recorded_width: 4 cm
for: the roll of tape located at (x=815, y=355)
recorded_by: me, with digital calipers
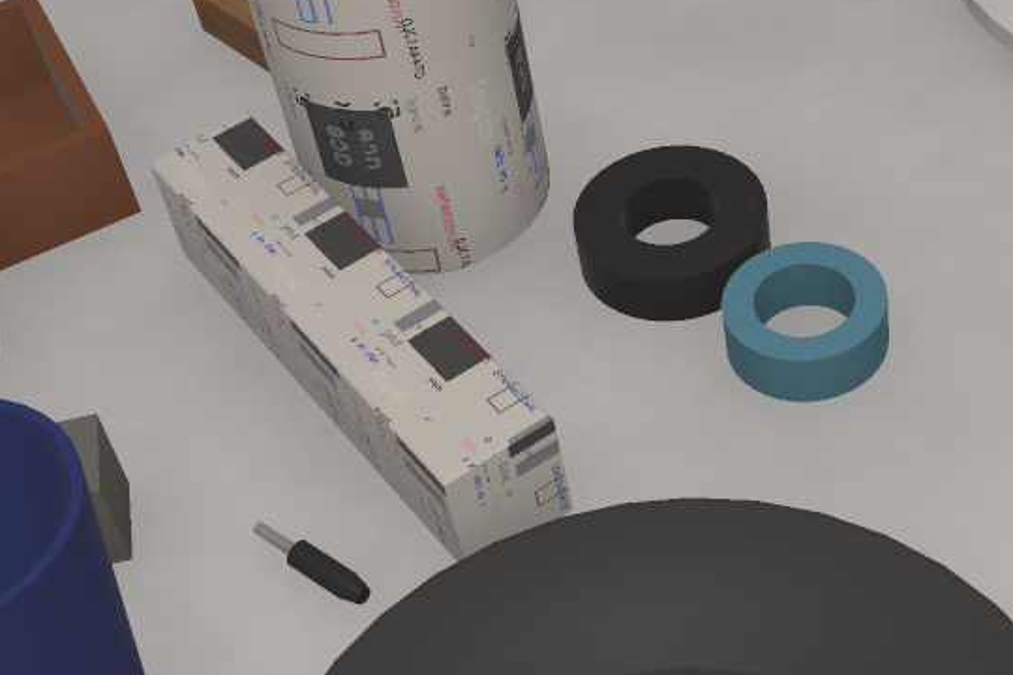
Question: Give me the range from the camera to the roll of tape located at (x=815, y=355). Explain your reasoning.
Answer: True size = 4.0 cm (as stated)
Edges: (725, 321), (888, 321)
Size in pixels = 888 − 725 = 163 px
Focal length ≈ 2110 px
Depth = focal length × true size ÷ size in pixels = 2110 × 4.0 ÷ 163 = 51.8 cm
